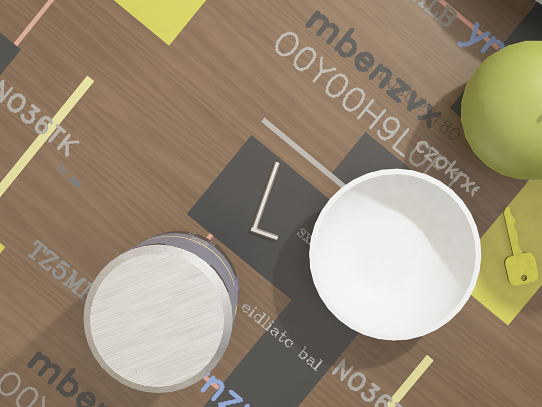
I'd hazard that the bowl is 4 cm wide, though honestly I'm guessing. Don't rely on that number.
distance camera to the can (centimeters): 44
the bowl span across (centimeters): 10
